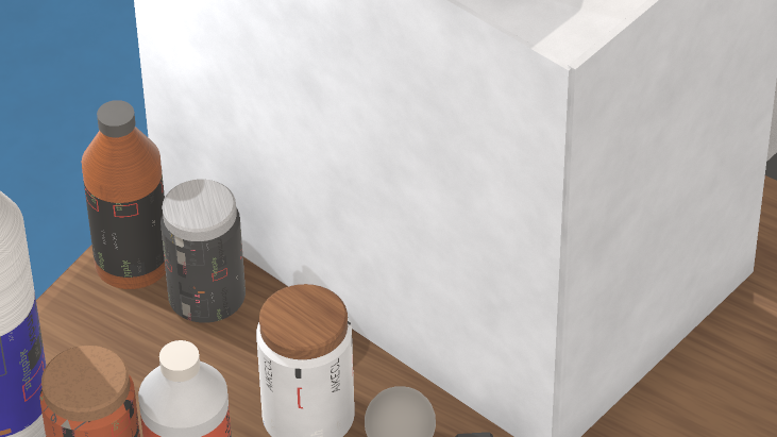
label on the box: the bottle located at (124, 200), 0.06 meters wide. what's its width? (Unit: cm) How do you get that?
Physical span = 6.0 cm (as stated)
There's nothing to calculate: the width is 6.0 cm.
